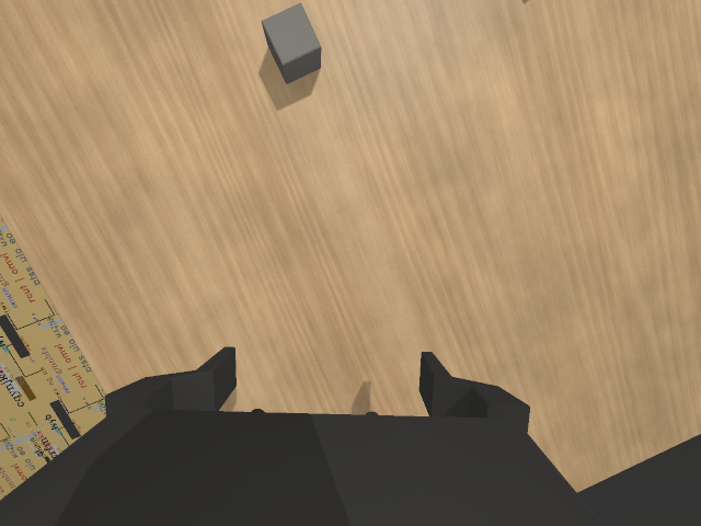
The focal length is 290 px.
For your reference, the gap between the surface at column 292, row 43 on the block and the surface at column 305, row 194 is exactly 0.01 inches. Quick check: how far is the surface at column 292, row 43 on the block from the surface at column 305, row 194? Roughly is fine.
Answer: About 3 inches, going by the photo. Is 0.01 inches a typo?
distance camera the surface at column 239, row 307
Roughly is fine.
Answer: Around 7 inches.
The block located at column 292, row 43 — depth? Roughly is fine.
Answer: 6 inches or so.
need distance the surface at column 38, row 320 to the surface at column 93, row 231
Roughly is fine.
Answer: It's about 48 inches.
